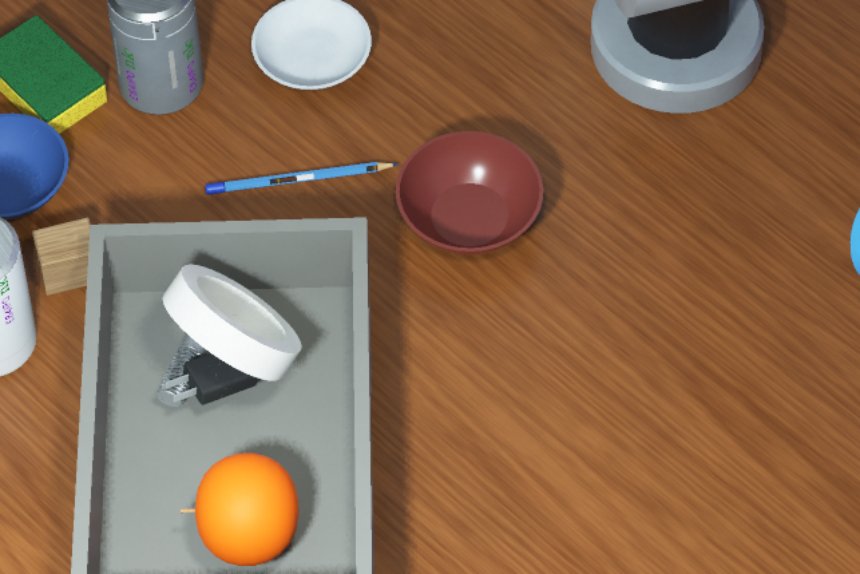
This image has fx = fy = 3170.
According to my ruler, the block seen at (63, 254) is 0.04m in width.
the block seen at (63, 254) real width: 0.04m
